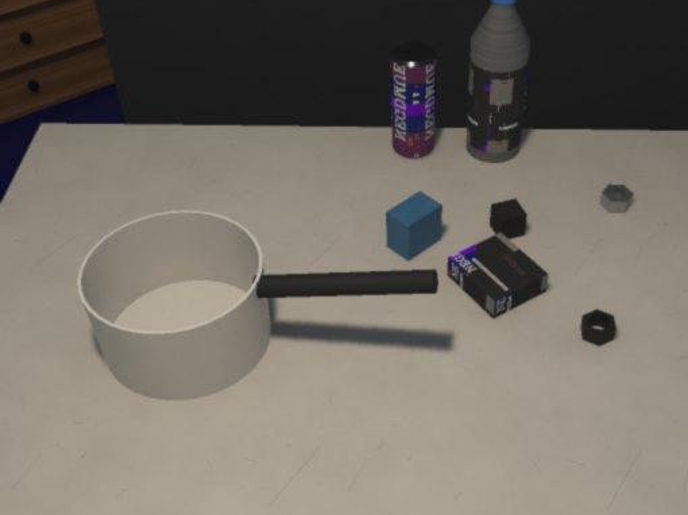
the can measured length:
0.139 m
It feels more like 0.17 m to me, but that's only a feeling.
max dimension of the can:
0.139 m
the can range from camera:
1.108 m
